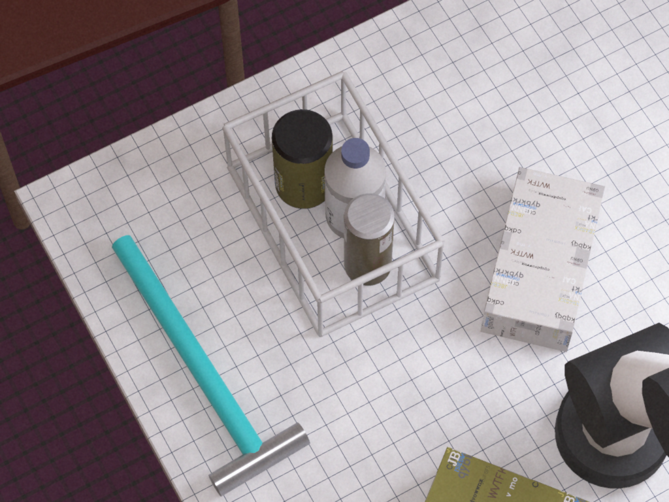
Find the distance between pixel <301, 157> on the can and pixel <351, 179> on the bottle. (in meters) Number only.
0.06
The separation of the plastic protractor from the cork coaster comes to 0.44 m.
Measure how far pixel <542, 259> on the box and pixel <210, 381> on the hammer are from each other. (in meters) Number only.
0.38
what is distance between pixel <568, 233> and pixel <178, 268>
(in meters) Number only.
0.43
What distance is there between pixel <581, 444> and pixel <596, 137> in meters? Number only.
0.38
